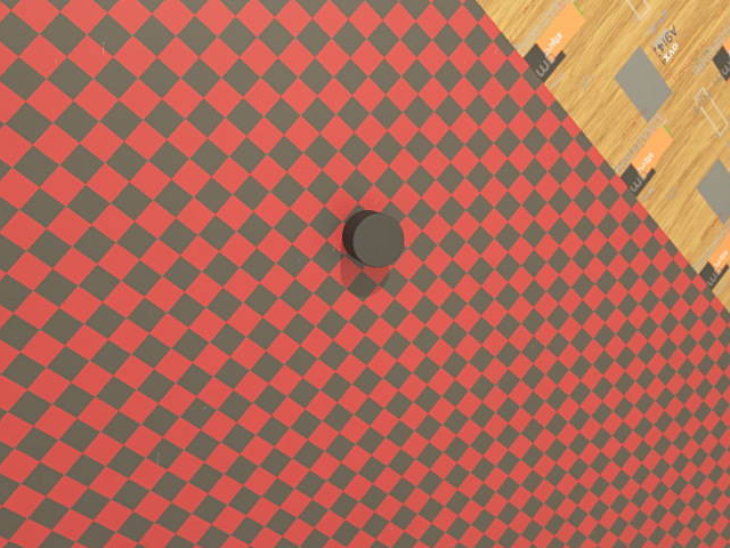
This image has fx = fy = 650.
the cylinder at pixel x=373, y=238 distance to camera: 15.3 inches
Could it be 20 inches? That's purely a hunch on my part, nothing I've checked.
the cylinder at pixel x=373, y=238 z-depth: 15.3 inches
